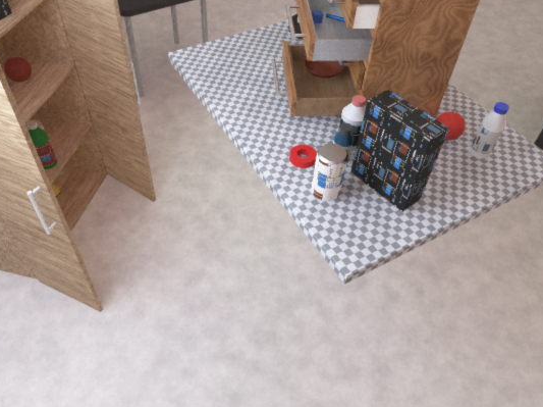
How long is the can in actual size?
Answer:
Approximately 130 mm.
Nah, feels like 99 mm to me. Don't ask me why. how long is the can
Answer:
Approximately 130 mm.
